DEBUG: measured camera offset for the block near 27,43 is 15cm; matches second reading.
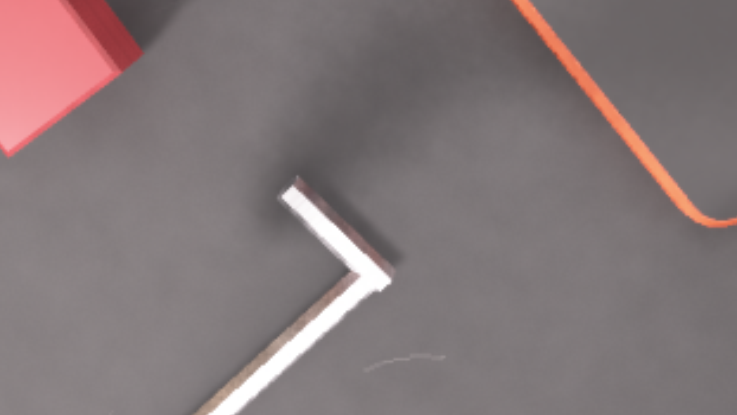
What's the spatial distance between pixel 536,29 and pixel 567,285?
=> ~5.2cm
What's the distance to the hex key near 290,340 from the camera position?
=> ~18.9cm
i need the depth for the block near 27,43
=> 15cm
